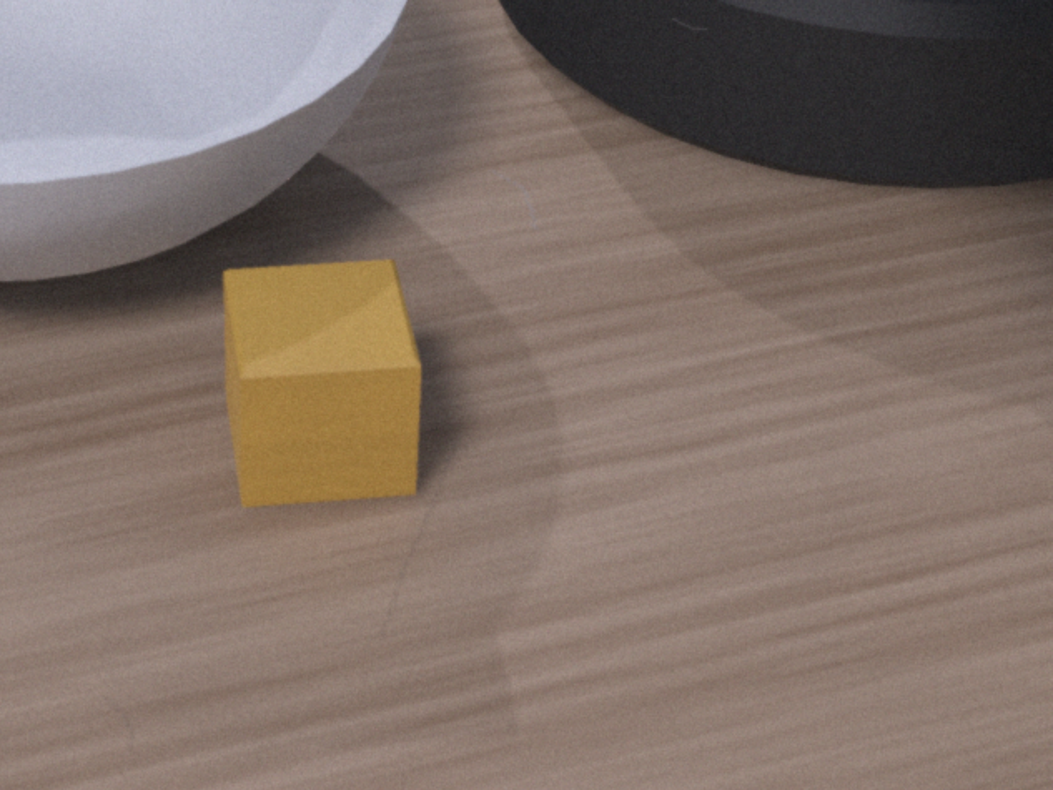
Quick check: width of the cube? 2.7 centimeters
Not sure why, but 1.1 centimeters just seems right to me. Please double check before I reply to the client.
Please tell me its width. 2.7 centimeters
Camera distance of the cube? 33.8 centimeters
